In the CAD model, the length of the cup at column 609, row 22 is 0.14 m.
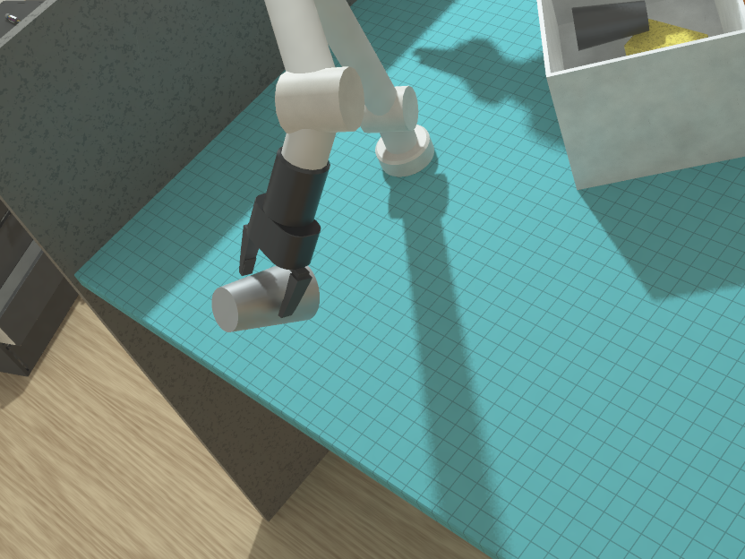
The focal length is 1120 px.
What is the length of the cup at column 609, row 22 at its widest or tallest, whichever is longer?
0.14 m
